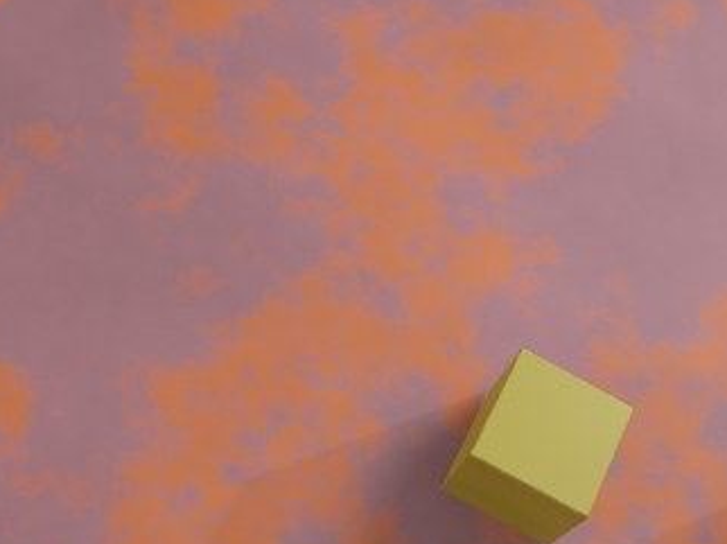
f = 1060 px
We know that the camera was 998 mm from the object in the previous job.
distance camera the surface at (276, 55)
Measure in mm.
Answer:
413 mm.
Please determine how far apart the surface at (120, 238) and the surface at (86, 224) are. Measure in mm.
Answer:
12 mm.
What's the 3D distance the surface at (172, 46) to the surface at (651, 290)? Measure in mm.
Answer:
200 mm.
